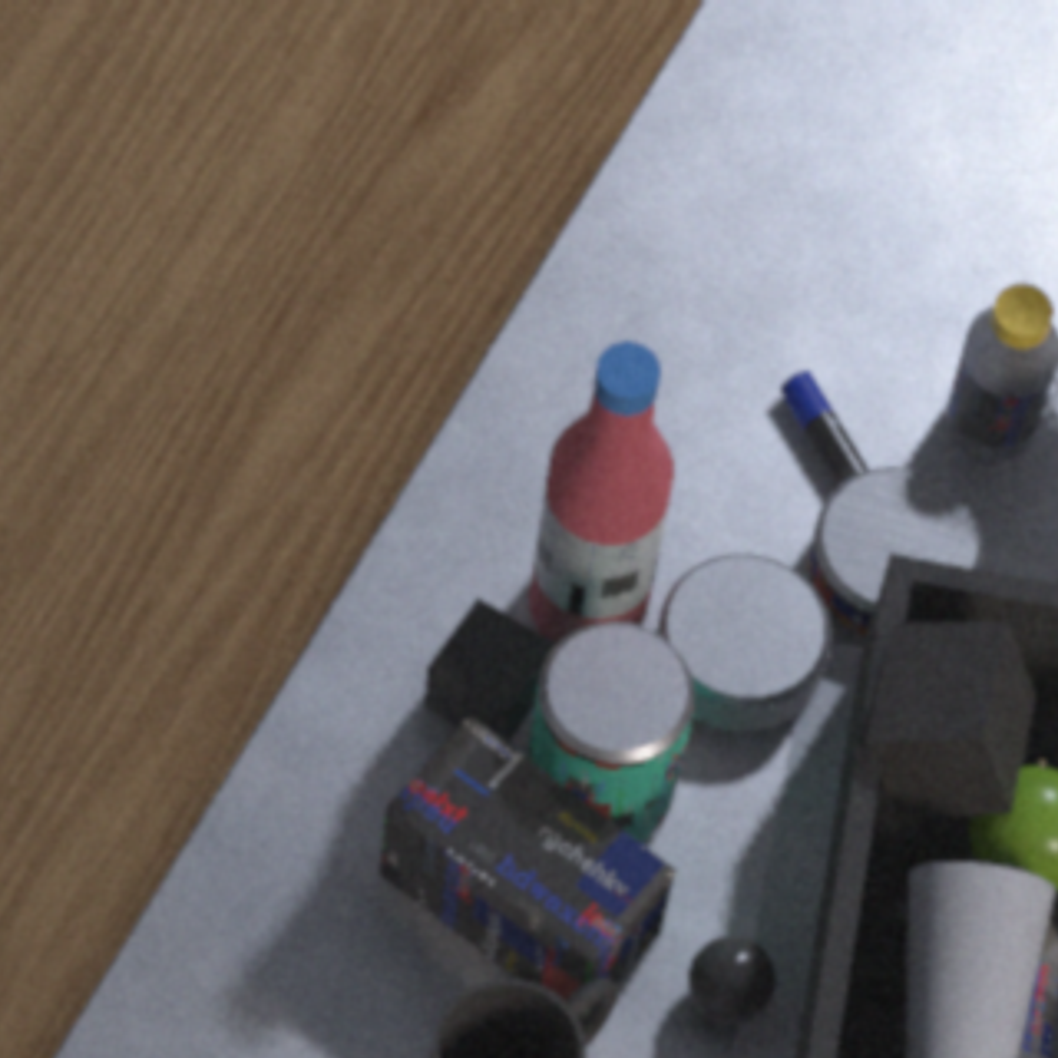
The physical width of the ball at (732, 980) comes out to 0.04 m.
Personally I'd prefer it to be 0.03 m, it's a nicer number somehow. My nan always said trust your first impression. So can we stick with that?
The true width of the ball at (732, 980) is 0.04 m.
